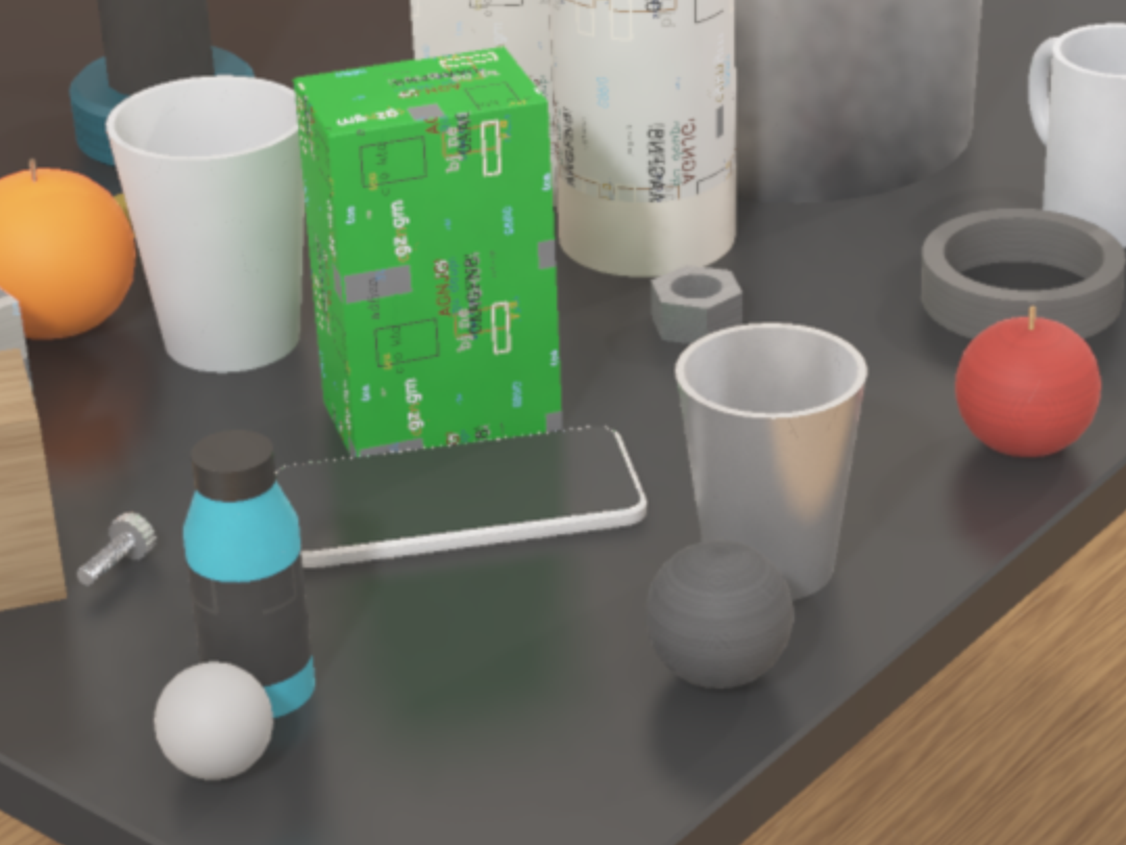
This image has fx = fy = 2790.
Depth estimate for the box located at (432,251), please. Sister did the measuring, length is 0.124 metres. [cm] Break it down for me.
Real size ≈ 12.4 cm (as stated)
Endpoints: (417, 58), (453, 443)
Size in pixels = √((453 - 417)² + (443 - 58)²) = 387 px
Depth = focal length × real size / size in pixels = 2790 × 12.4 / 387 = 89.4 cm
